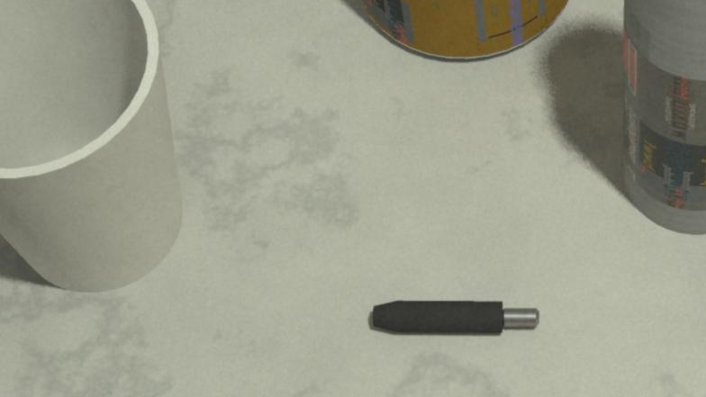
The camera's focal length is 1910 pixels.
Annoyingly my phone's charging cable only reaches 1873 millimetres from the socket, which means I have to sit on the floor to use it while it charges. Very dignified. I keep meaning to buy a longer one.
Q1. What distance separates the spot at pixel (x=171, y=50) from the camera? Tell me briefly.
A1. Its depth is about 636 millimetres.

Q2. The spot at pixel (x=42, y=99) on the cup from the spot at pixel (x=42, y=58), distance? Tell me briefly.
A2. It's about 17 millimetres.

